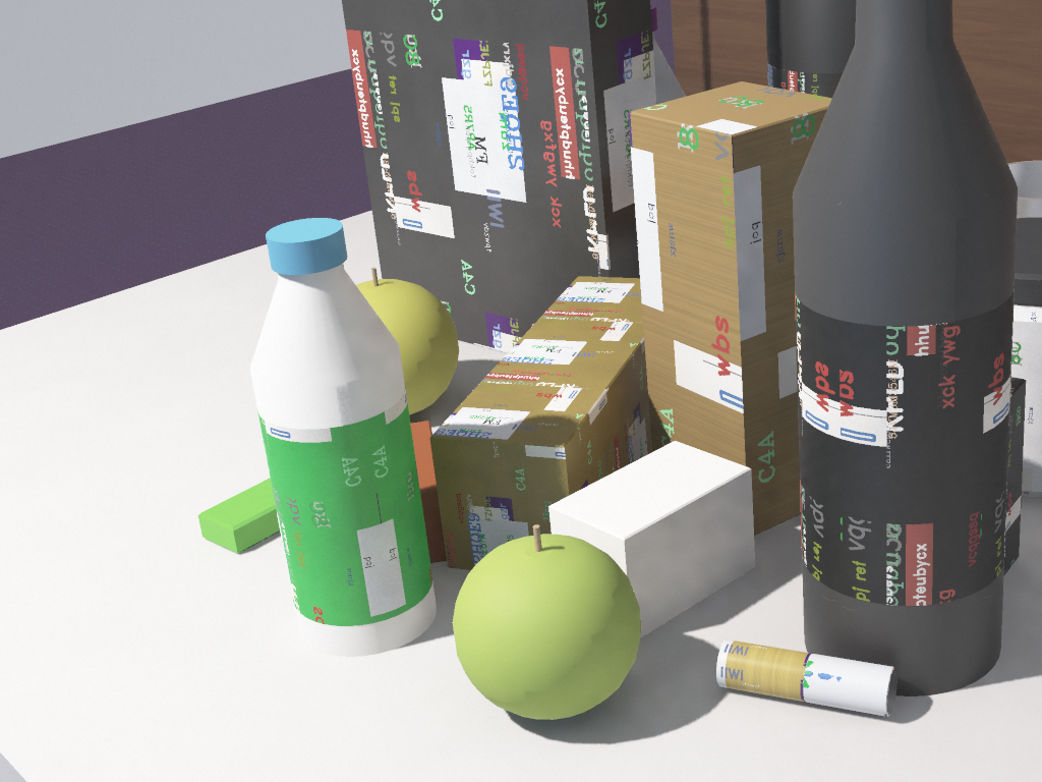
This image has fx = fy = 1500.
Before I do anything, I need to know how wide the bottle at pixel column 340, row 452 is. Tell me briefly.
0.059 m, roughly.
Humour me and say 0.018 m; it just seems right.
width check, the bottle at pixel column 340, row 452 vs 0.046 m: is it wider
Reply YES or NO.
YES
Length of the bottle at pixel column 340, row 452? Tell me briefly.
Somewhere around 0.182 m.
